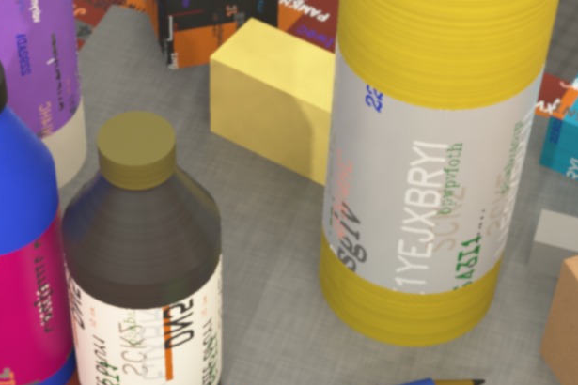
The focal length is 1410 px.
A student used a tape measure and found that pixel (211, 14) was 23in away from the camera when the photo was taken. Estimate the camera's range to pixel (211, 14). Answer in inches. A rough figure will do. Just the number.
23

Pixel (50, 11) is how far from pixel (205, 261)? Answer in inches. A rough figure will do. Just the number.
5

